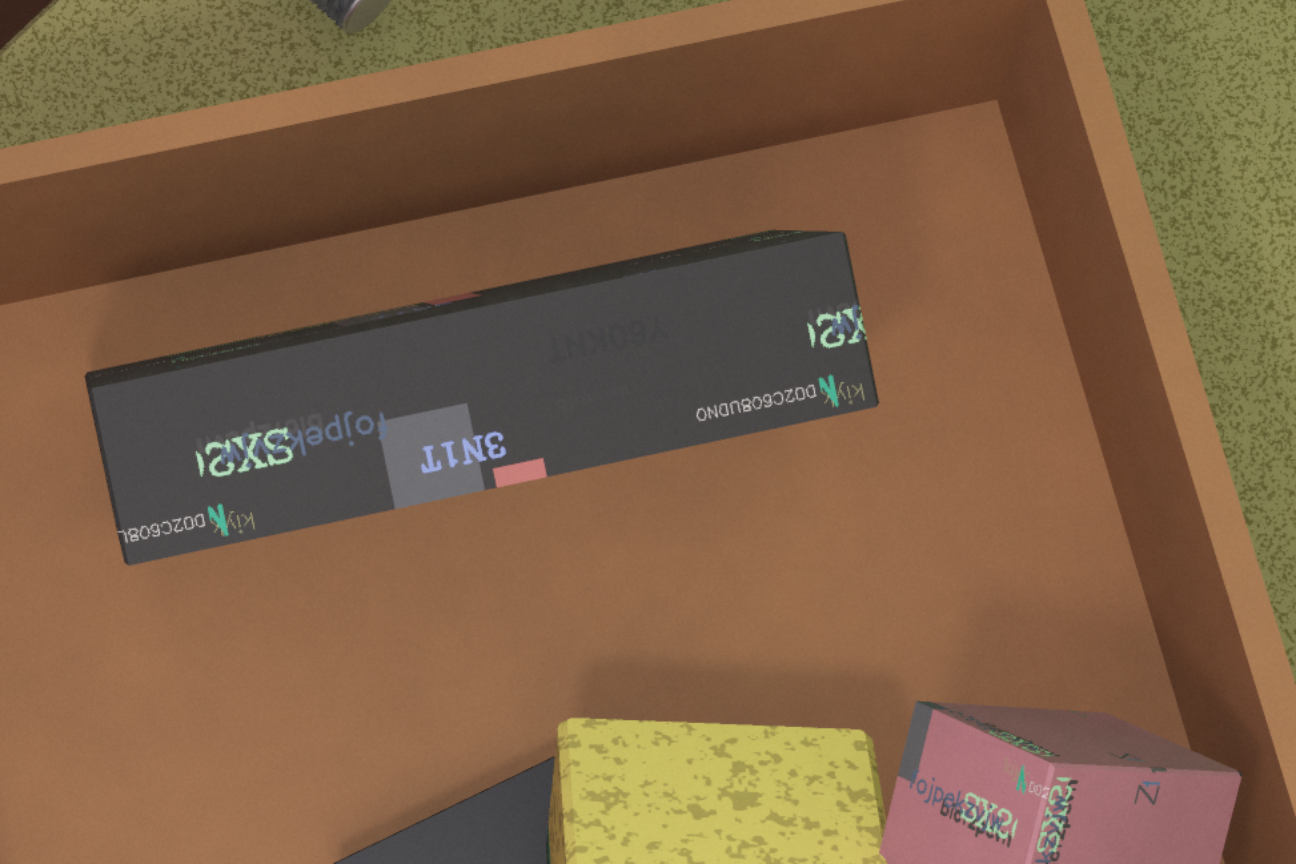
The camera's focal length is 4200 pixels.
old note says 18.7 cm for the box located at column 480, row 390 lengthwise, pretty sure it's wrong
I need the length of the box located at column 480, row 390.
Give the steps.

Distance ≈ 92.0 cm
Edges: (103, 469), (861, 312)
Size in pixels = √((861 - 103)² + (469 - 312)²) = 774 px
Physical size = distance · size in pixels / focal length = 92.0 · 774 / 4200 = 17.0 cm
